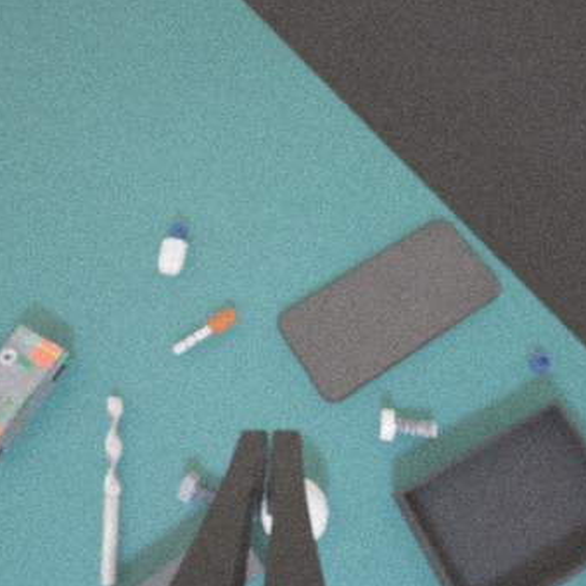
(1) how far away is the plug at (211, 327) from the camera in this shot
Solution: 45.4 cm
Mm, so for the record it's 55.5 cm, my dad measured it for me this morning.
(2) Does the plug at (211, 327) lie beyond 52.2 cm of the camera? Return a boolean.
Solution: true
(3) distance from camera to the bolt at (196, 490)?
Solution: 50.6 cm
